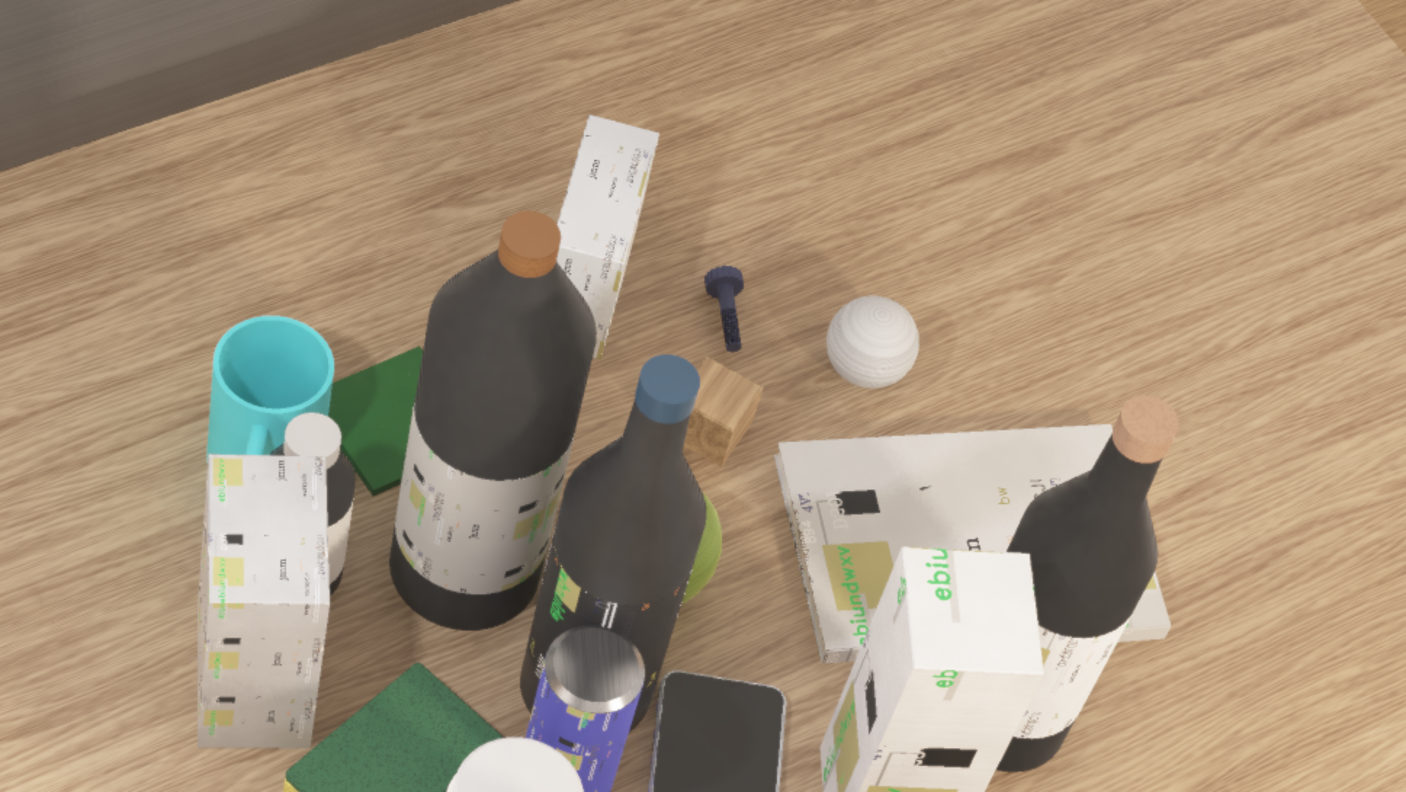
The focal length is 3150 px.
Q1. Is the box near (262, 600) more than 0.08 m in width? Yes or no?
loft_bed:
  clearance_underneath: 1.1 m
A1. No

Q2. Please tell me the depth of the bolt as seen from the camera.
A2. 1.95 m

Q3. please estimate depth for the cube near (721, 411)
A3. 1.87 m

